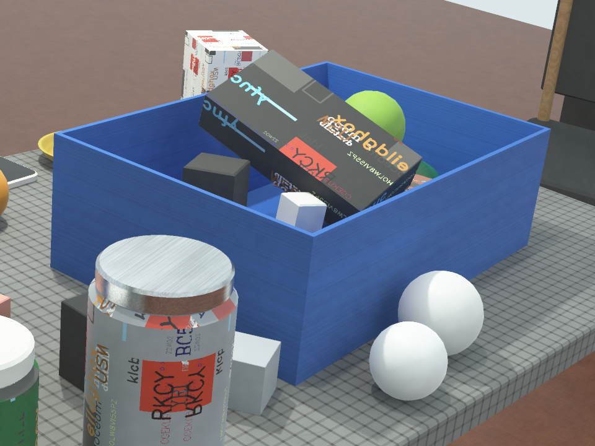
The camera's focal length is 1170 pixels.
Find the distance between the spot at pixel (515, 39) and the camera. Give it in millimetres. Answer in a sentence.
The distance between the lens and the spot at pixel (515, 39) is 5426 mm.
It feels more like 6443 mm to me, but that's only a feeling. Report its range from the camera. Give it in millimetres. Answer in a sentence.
The distance between the lens and the spot at pixel (515, 39) is 5426 mm.
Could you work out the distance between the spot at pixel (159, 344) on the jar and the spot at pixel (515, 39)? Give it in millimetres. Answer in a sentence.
In the real scene, the spot at pixel (159, 344) on the jar and the spot at pixel (515, 39) are separated by 4985 mm, point to point.
